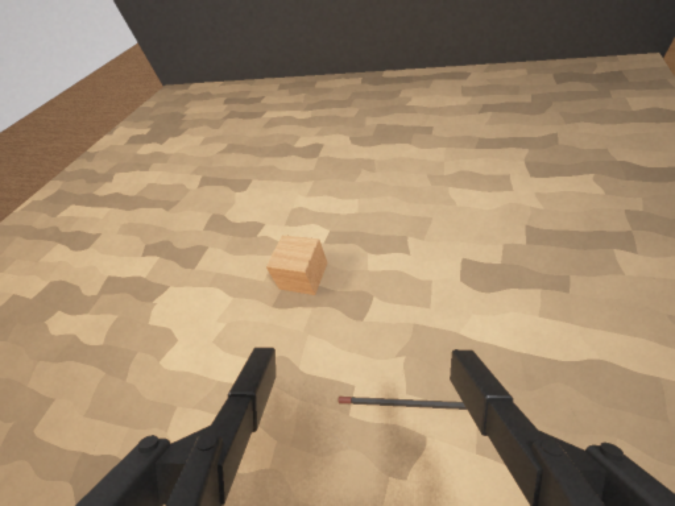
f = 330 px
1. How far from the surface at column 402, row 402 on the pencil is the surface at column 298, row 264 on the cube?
20 cm
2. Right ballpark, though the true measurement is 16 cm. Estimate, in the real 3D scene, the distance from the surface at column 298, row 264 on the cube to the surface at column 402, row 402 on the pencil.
16 cm
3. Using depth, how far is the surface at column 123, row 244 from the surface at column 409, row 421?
45.5 cm
